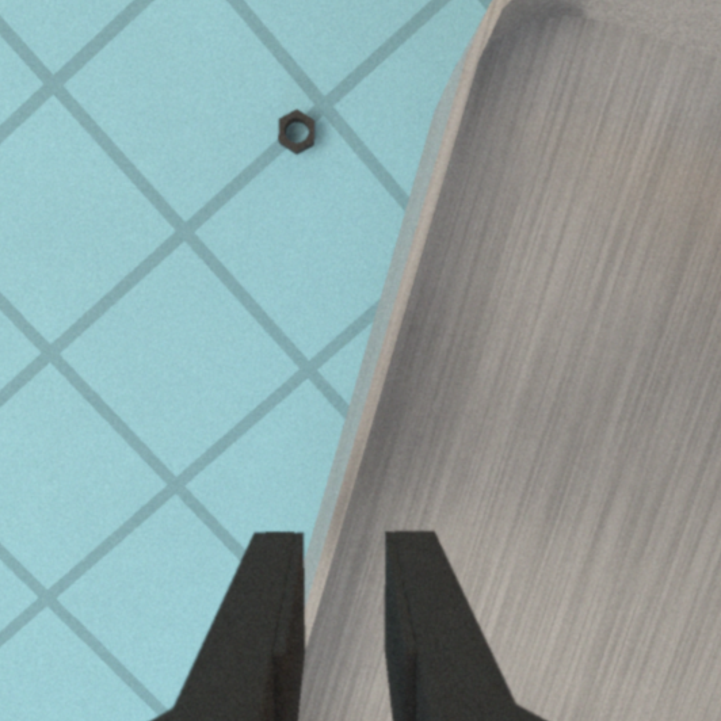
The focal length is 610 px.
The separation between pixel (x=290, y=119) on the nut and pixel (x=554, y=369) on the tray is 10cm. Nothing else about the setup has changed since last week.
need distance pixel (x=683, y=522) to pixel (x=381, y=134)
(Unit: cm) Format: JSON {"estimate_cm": 14.2}
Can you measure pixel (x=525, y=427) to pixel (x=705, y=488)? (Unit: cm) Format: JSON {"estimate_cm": 5.7}
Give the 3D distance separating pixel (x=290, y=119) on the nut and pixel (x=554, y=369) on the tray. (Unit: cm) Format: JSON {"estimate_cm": 10}
